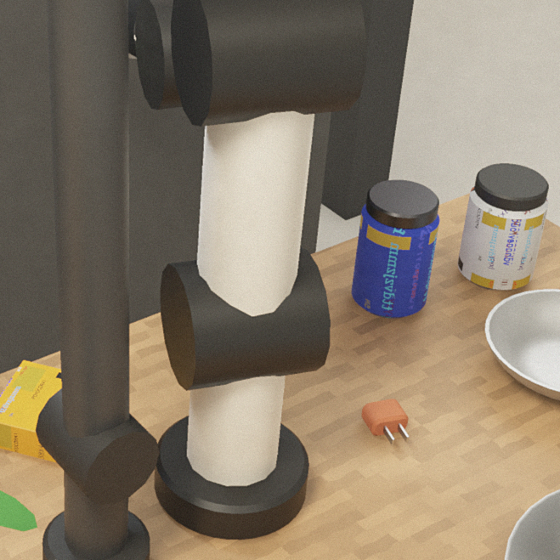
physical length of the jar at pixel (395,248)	12.5 cm
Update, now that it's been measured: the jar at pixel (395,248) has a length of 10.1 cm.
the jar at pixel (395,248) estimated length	10.1 cm
